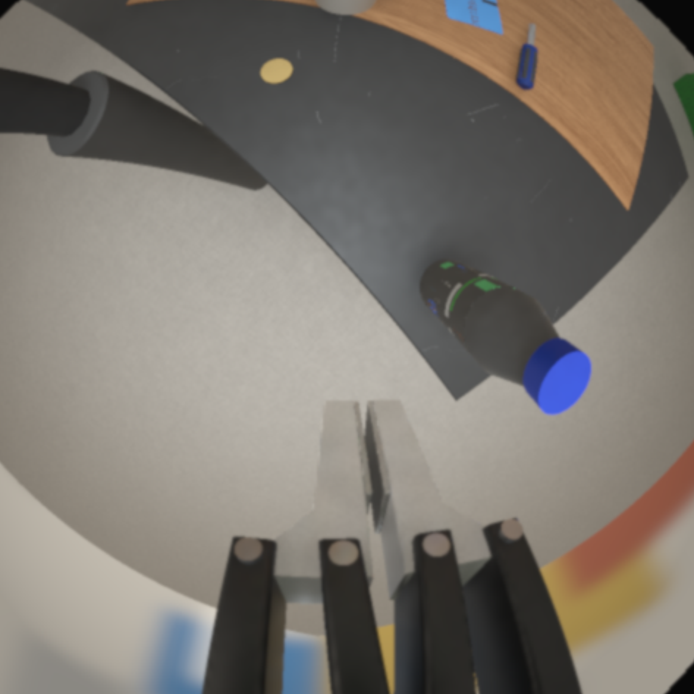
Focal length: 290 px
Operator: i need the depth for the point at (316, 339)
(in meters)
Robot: about 1.015 m
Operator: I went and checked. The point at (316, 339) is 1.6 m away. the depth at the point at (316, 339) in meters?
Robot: 1.6 m
